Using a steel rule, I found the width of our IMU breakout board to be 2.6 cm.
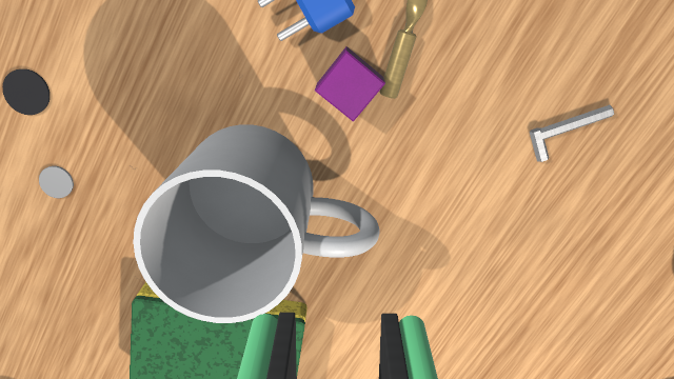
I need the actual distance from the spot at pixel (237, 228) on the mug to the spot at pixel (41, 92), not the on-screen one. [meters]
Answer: 0.132 metres.
